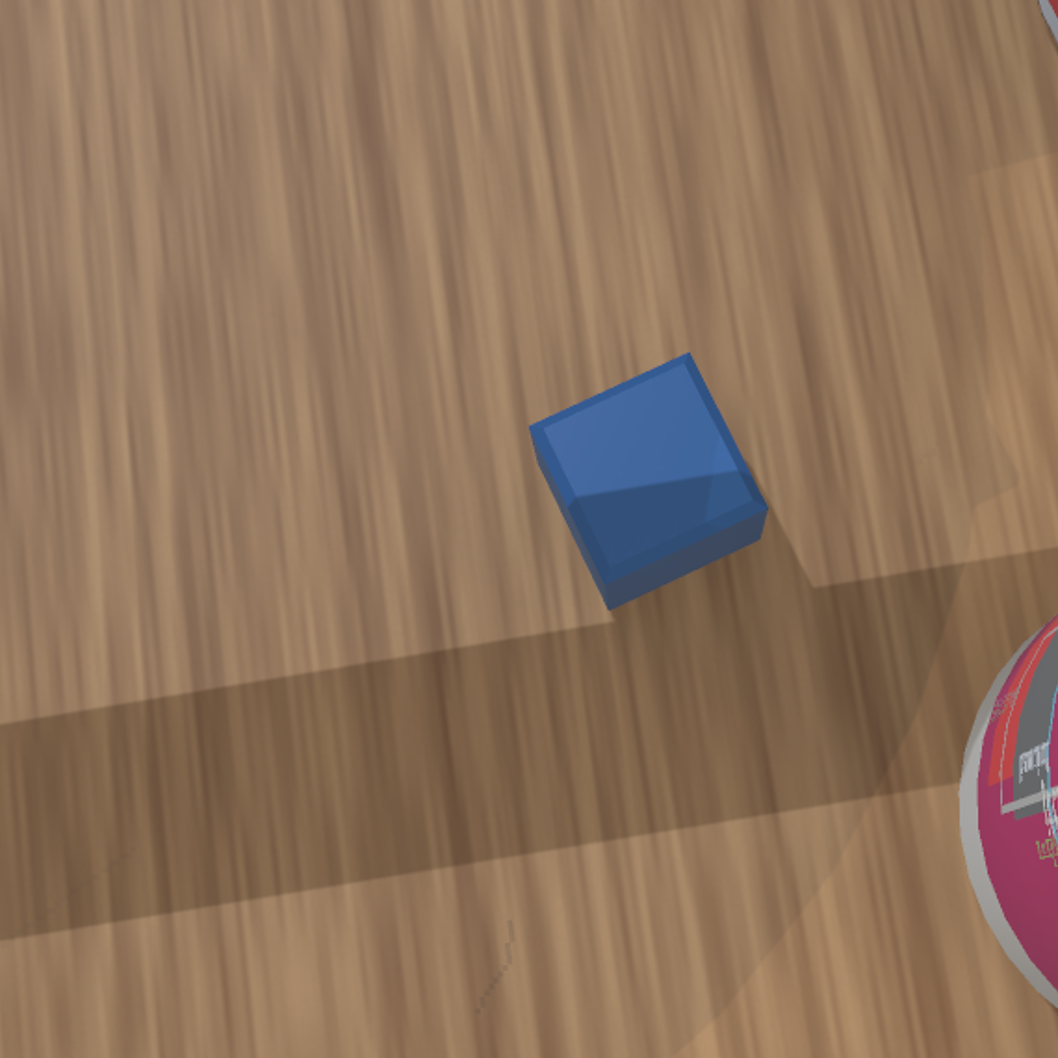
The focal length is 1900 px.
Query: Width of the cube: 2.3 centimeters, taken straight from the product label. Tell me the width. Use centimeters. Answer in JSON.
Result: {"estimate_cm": 2.3}
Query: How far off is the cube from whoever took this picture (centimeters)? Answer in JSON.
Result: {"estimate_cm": 23.5}
